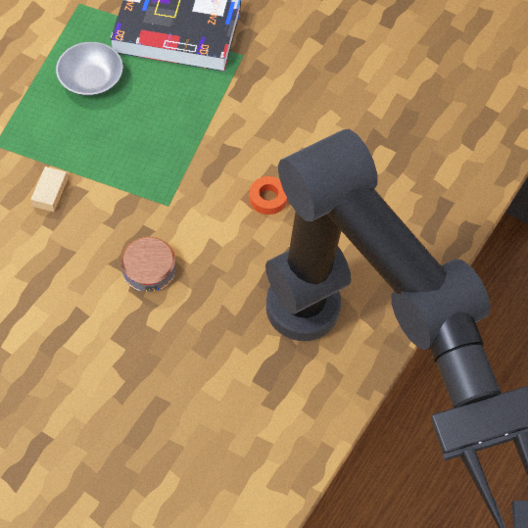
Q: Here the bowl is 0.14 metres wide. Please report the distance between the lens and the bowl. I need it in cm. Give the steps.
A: Actual span = 14.0 cm (given)
Edge pixels: (56, 68), (121, 68)
Span in pixels = 121 - 56 = 65 px
Focal length ≈ 1180 px
Depth = focal length * actual span / span in pixels = 1180 * 14.0 / 65 = 254.2 cm
